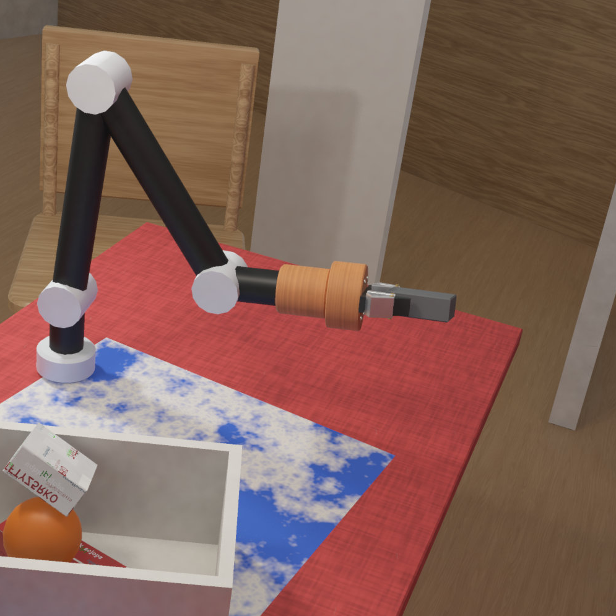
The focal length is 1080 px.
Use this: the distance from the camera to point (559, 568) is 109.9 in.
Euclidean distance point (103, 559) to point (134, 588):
6.7 in
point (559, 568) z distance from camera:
109.9 in
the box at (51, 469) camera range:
47.3 in
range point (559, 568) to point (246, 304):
50.6 in
